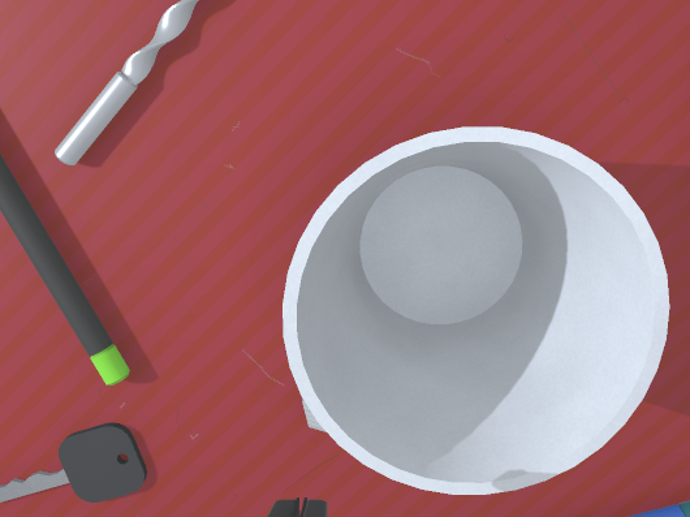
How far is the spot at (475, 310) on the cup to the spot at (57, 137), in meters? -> Around 0.143 m.
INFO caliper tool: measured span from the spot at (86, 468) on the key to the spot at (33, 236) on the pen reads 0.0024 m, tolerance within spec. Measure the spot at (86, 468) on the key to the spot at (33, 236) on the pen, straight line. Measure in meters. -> About 0.083 m, going by the photo. Is 0.0024 m a typo?
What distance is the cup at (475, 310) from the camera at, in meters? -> 0.22 m, roughly.
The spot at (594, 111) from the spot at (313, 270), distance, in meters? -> Roughly 0.111 m in a straight line.
